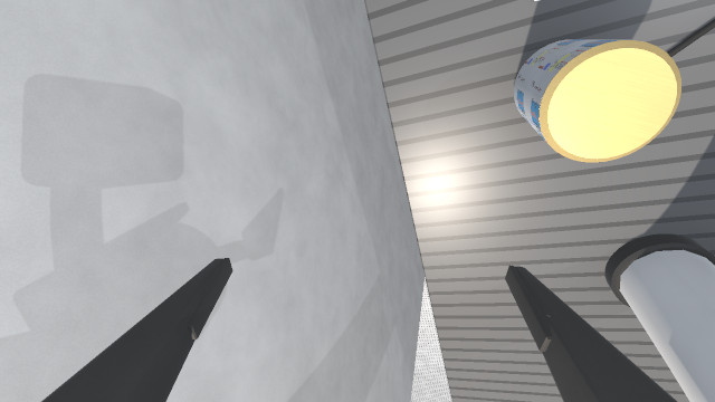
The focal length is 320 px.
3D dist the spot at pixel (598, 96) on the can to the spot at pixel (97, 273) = 0.296m
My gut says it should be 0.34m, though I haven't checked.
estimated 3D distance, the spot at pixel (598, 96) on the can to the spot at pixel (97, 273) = 0.296m
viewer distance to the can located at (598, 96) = 0.195m
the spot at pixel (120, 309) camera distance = 0.168m
